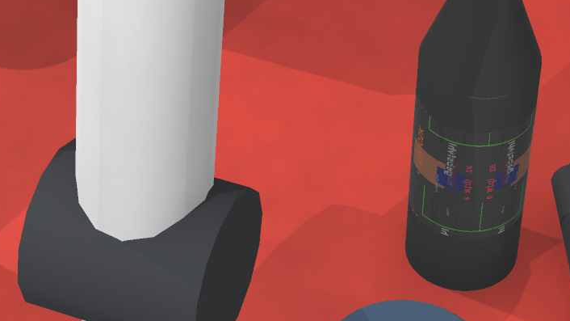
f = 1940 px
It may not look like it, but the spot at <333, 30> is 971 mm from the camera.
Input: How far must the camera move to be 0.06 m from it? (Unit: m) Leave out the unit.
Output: 0.911
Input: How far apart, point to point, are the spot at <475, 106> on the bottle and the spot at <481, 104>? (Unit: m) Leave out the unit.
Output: 0.003
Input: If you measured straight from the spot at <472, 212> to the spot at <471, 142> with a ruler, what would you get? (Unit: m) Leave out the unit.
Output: 0.04
